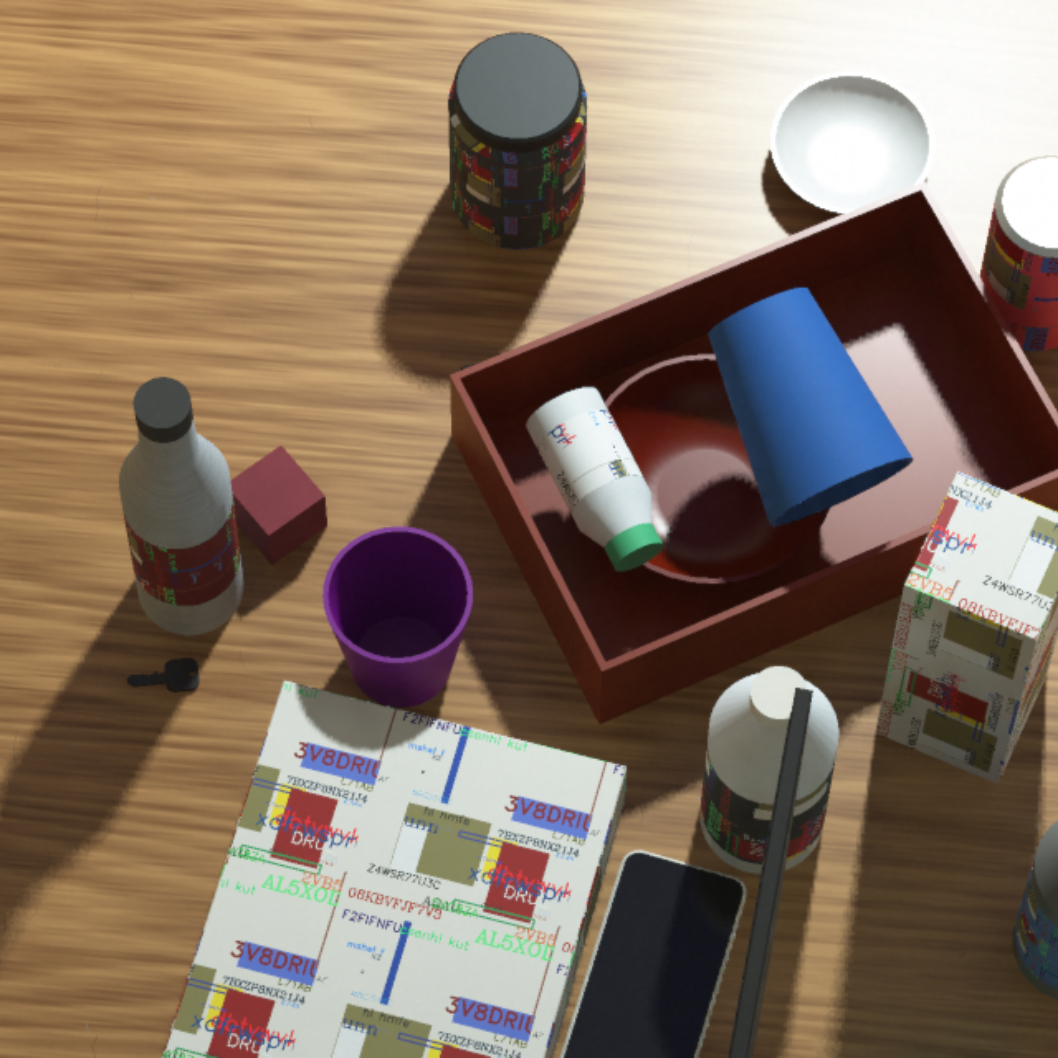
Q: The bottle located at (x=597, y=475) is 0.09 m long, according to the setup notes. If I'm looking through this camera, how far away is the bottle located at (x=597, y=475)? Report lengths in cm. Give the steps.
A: True size = 9.0 cm (your figure)
Edge pixels: (555, 397), (642, 563)
Size in the image = √((642 − 555)² + (563 − 397)²) = 187 px
Focal length ≈ 4430 px
Distance from the camera = focal length × true size / size in the image = 4430 × 9.0 / 187 = 213.2 cm
